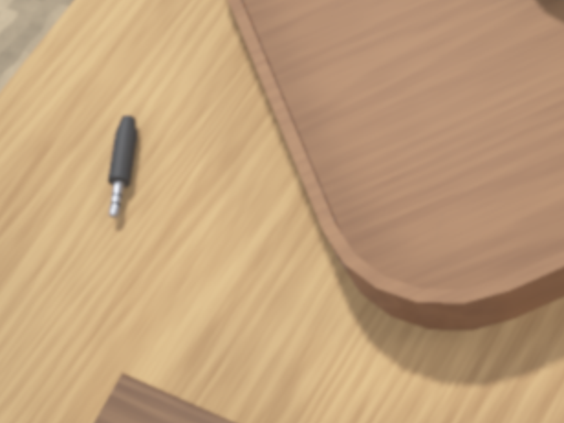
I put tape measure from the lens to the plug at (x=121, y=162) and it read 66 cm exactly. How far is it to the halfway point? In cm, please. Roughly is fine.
33

